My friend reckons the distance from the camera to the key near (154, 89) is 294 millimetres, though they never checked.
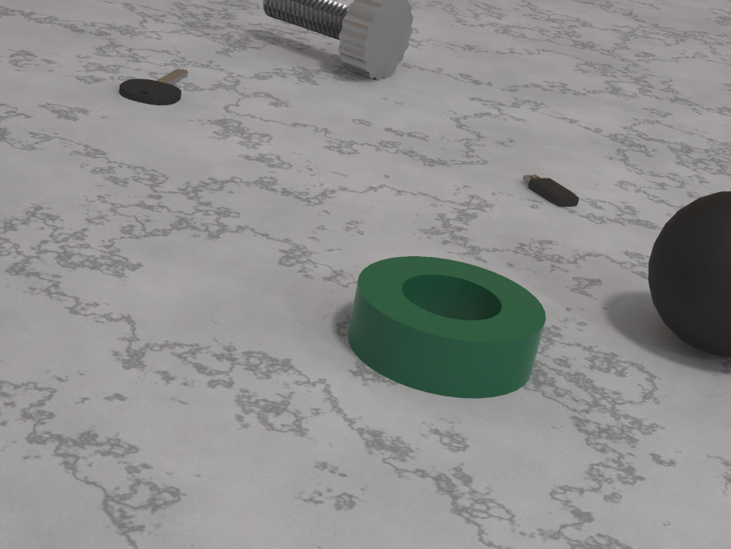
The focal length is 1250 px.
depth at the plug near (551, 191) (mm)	551
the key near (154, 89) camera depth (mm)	590
